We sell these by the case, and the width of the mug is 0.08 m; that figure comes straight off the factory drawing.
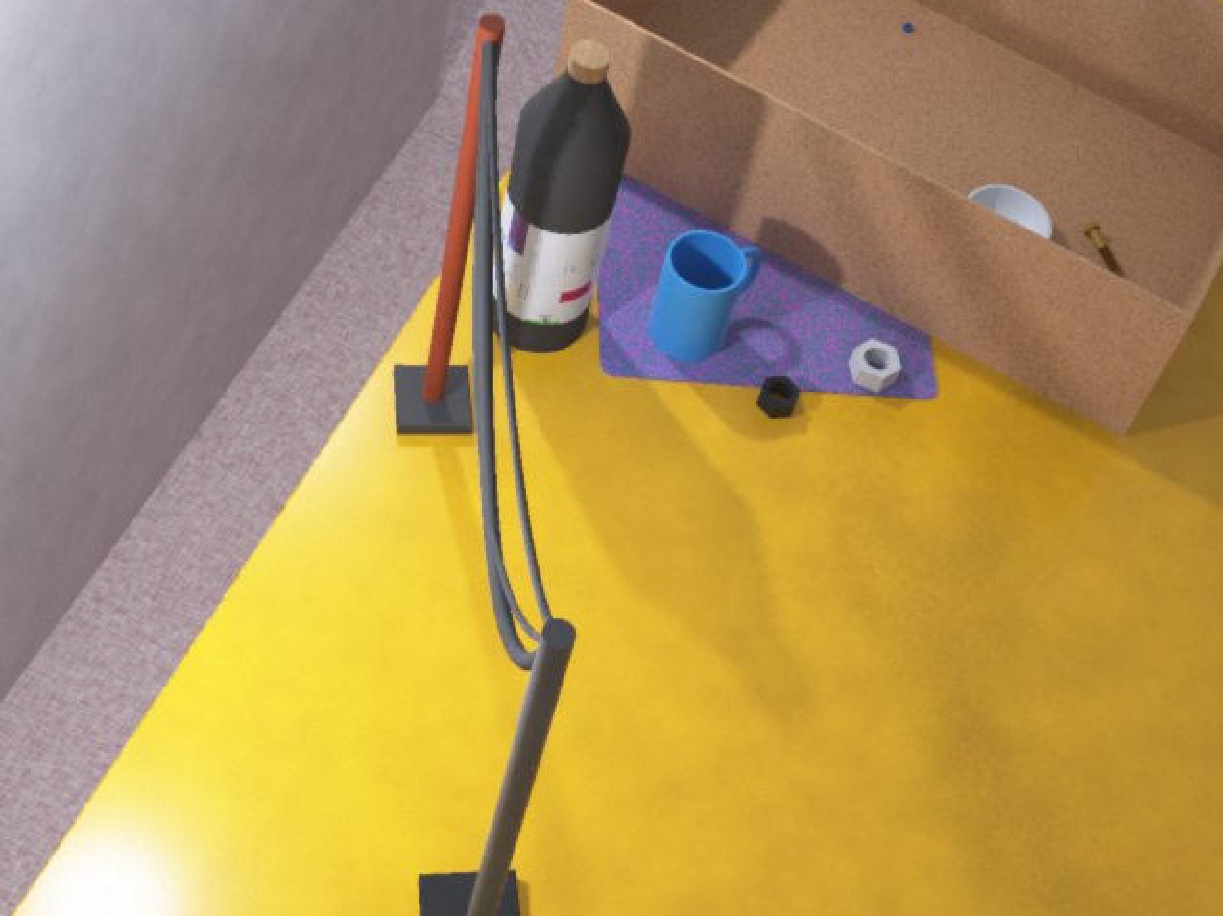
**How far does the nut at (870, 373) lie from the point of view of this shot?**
2.24 m

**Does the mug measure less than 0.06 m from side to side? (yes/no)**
No

